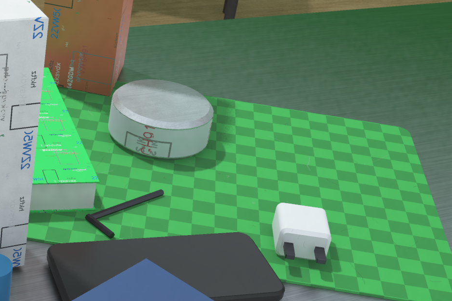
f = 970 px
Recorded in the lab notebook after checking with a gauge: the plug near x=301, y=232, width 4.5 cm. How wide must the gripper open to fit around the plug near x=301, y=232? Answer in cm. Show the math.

Real size = 4.5 cm (your figure)
There's nothing to calculate: the width is 4.5 cm.
